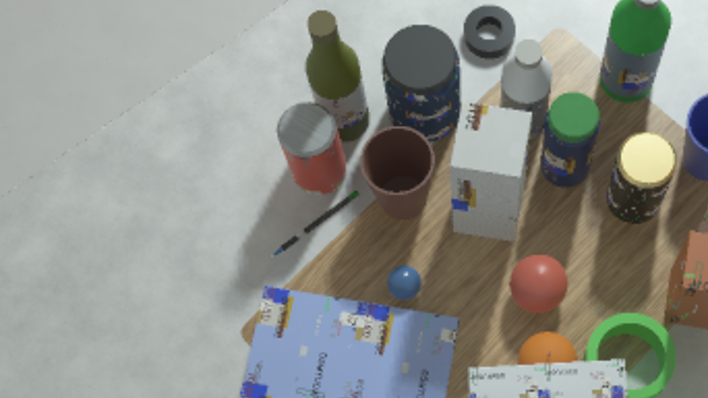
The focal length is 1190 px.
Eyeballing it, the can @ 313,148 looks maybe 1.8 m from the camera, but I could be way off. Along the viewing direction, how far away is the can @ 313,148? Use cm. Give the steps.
True size ≈ 5.9 cm
Opposite edges: (287, 157), (338, 140)
Size in the image = √((338 - 287)² + (157 - 140)²) = 54 px
Depth = focal length × true size / size in the image = 1190 × 5.9 / 54 = 130.0 cm
